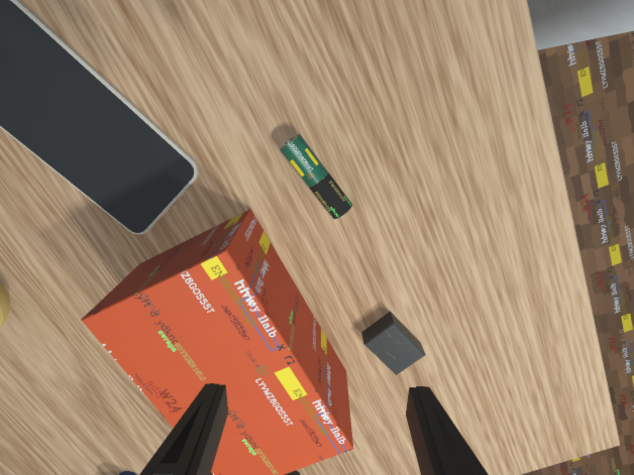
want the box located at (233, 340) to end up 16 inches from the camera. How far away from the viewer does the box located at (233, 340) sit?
around 9 inches
